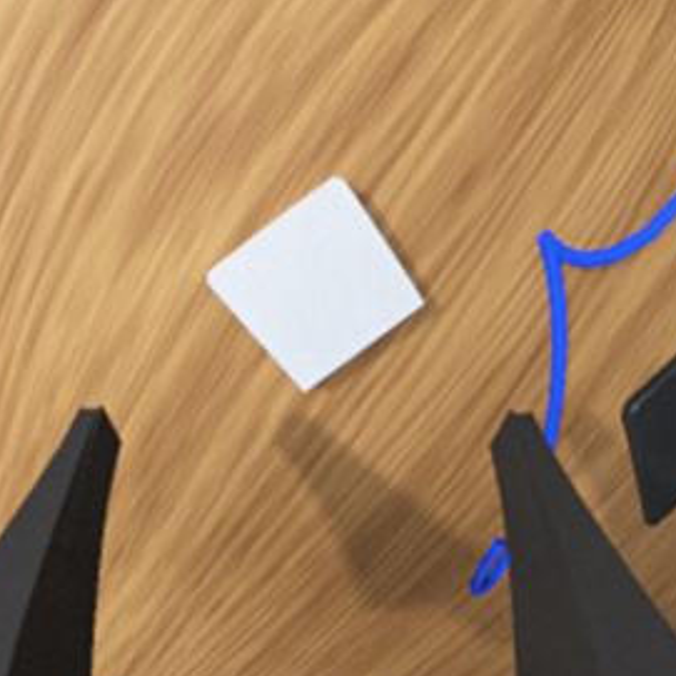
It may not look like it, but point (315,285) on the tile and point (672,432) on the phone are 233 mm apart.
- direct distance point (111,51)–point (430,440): 184 mm.
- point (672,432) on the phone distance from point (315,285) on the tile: 233 mm.
